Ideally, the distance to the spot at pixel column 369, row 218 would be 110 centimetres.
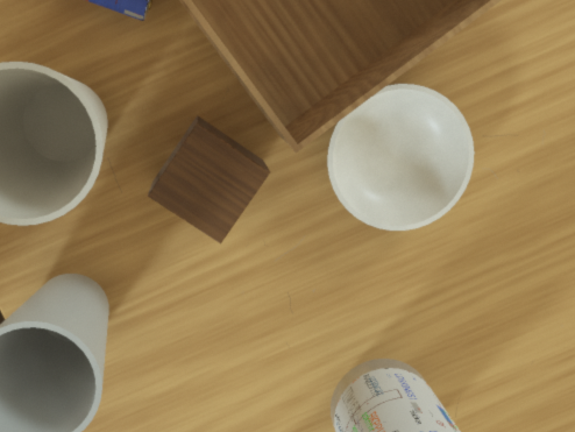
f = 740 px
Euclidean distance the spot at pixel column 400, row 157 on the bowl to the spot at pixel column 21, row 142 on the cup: 22.7 centimetres
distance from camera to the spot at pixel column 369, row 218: 44.5 centimetres
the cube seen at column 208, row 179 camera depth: 40.3 centimetres
